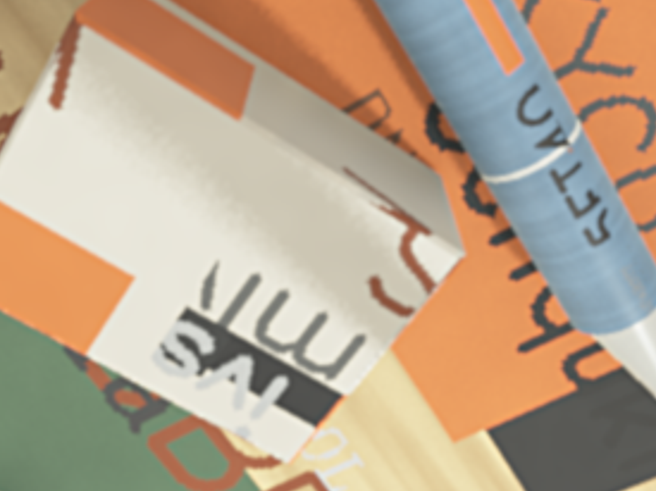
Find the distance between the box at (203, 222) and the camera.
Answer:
12.2 centimeters
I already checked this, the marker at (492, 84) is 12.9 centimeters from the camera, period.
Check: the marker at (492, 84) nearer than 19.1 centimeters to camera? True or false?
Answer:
true
